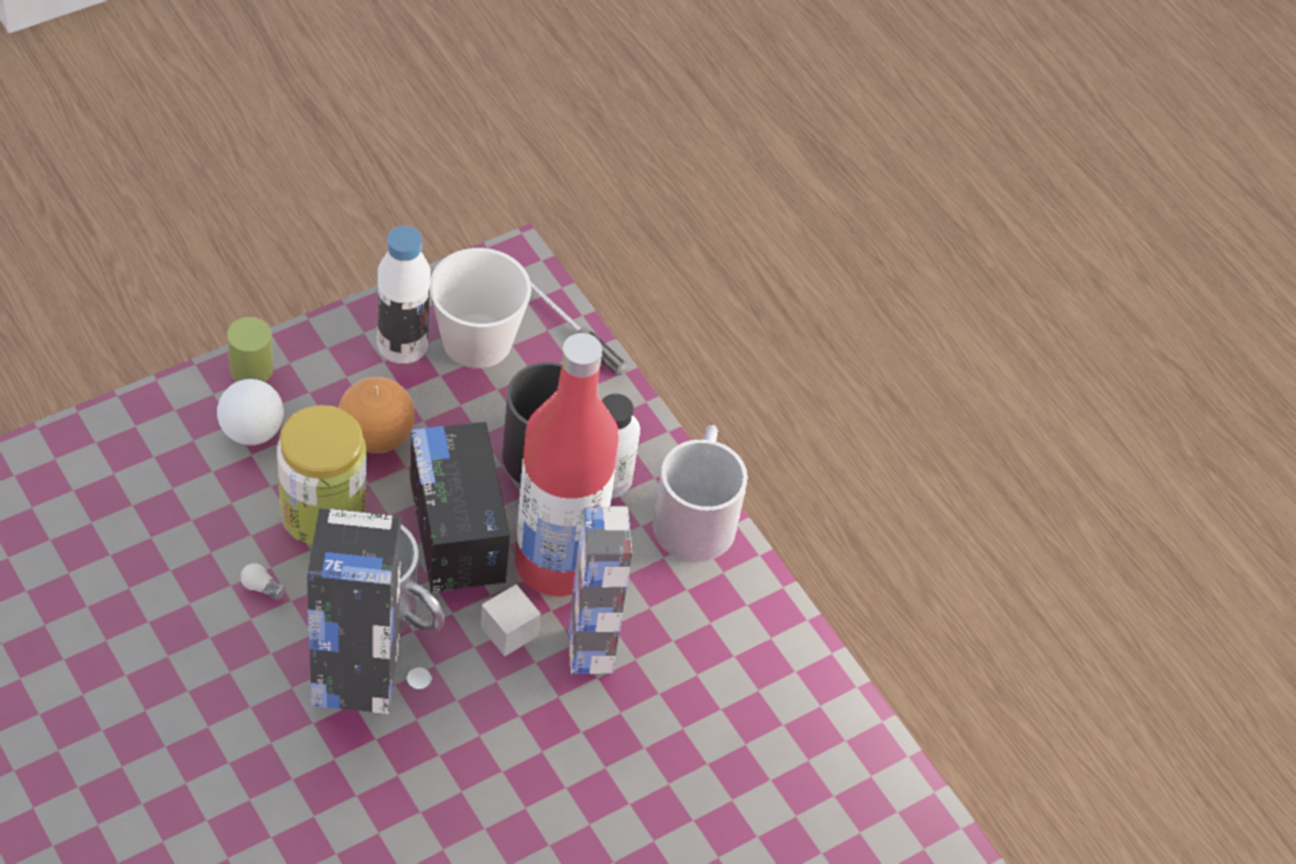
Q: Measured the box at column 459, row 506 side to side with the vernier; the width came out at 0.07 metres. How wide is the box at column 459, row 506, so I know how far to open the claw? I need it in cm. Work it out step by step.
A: Real size ≈ 7.0 cm (from the question)
No estimate is needed, so the answer is 7.0 cm.
